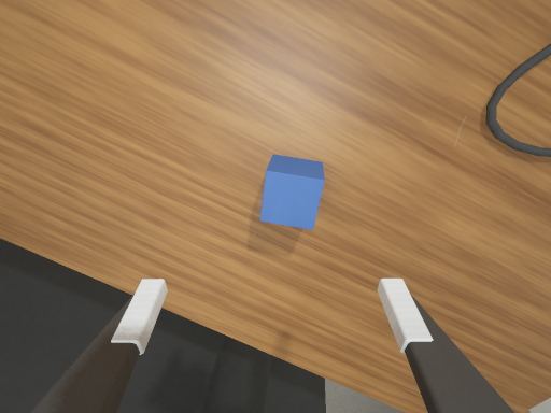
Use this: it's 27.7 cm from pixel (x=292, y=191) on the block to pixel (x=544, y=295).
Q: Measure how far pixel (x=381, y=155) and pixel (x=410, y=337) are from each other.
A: 16.1 cm
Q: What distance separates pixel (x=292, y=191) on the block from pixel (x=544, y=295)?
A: Straight line: 27.7 cm.
